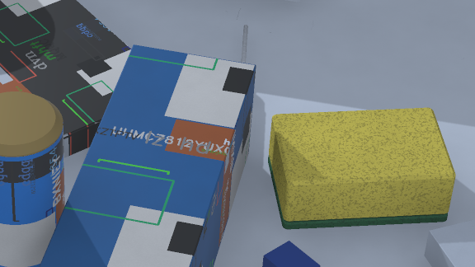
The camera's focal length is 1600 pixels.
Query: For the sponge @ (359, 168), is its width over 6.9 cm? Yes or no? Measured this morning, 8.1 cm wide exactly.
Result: yes
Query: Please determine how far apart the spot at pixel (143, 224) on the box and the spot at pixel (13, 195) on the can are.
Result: 8.2 cm
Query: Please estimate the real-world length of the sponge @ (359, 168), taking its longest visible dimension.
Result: 12.1 cm
